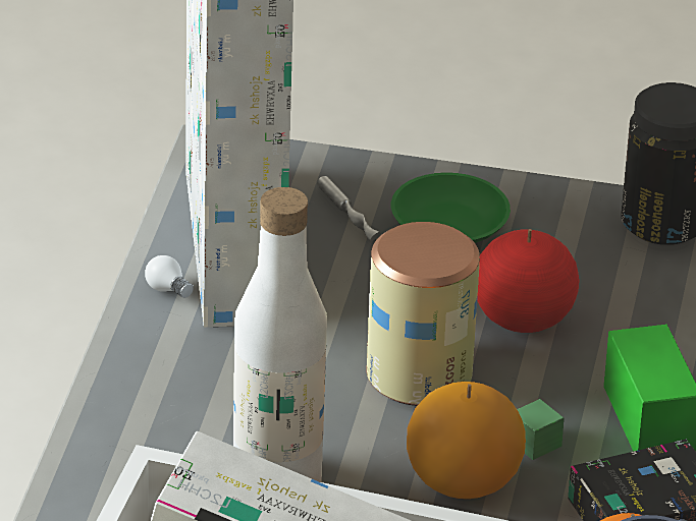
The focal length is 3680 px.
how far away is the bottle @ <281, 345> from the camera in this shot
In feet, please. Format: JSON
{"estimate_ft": 7.8}
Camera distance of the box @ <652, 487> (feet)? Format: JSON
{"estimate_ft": 8}
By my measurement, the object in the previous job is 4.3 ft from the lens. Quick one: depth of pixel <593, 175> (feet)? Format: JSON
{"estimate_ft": 12.8}
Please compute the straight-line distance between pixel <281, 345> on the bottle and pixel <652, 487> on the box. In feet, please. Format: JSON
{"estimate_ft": 0.9}
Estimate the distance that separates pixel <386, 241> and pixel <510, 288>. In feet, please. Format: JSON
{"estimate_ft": 0.4}
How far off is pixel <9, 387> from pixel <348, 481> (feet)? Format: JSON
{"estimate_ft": 3.7}
